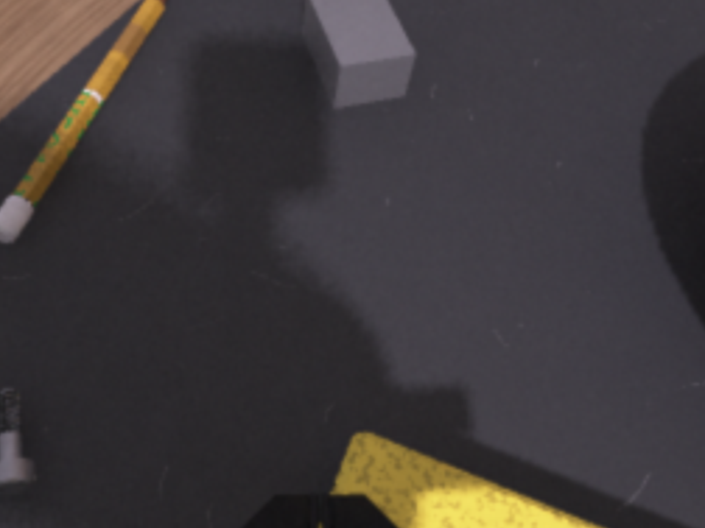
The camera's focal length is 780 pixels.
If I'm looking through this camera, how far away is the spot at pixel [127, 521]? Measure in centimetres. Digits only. 19.5
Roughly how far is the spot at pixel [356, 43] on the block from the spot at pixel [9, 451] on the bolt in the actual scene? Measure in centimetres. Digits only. 16.2
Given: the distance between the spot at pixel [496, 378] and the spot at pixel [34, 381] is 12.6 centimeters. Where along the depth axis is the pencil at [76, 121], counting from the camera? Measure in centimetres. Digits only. 24.4
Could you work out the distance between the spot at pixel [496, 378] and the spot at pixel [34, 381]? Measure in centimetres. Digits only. 12.6
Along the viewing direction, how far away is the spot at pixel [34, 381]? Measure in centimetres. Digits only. 20.9
